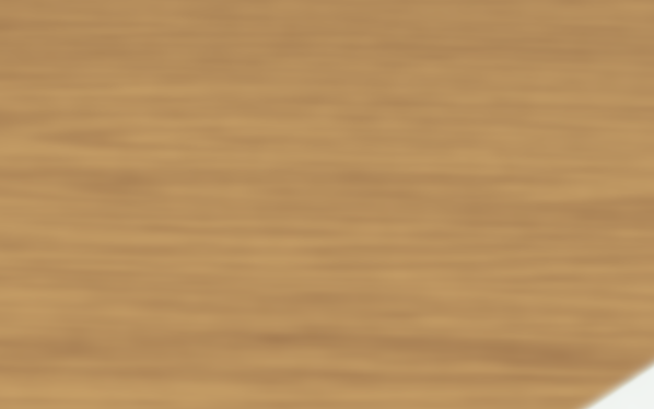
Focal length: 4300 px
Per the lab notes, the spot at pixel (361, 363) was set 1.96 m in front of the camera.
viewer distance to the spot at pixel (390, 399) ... 1.93 m.
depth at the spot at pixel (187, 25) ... 2.26 m.
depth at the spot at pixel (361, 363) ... 1.96 m.
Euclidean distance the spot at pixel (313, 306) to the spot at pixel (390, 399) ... 0.09 m.
